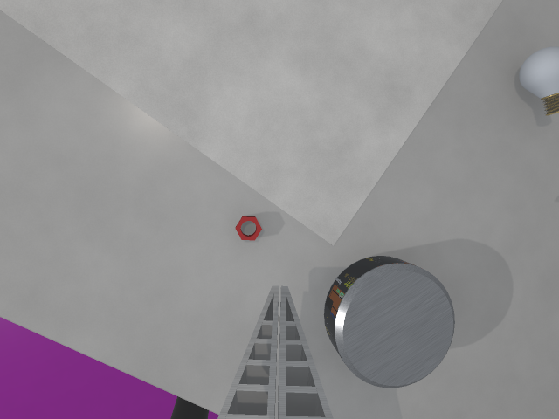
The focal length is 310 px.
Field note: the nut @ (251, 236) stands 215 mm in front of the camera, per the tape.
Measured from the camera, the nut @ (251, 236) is 215 mm away.
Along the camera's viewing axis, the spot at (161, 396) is 1043 mm out.
